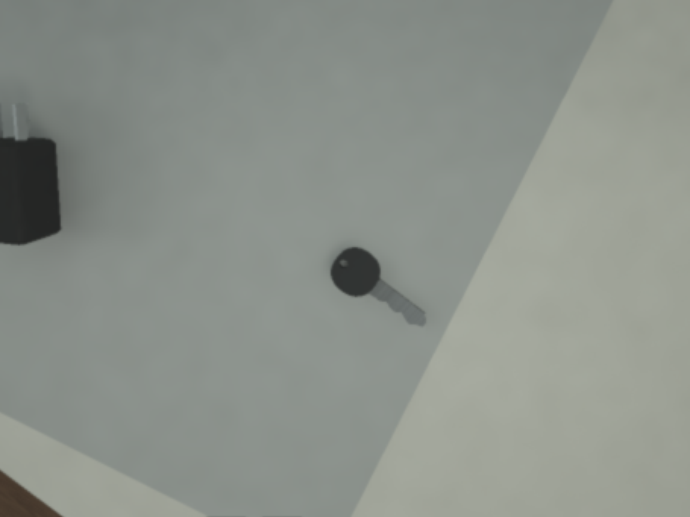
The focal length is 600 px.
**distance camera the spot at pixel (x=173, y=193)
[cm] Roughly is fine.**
about 28cm

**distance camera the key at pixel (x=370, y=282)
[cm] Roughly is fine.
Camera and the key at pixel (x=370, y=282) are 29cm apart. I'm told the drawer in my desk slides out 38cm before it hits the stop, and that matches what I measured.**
29cm

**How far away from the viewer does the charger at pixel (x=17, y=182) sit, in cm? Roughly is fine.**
about 27cm

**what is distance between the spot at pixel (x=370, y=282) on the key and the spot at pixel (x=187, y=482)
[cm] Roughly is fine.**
about 17cm

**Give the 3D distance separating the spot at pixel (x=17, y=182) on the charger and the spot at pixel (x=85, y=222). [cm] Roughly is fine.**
about 4cm

